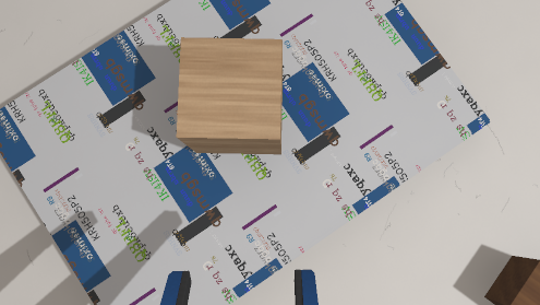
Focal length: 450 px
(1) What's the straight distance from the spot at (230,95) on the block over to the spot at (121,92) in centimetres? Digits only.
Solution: 6.8
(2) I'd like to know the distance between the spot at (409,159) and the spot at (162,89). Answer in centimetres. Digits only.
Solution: 11.7
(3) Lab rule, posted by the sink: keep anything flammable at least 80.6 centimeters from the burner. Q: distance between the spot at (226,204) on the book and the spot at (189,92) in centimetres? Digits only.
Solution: 5.6
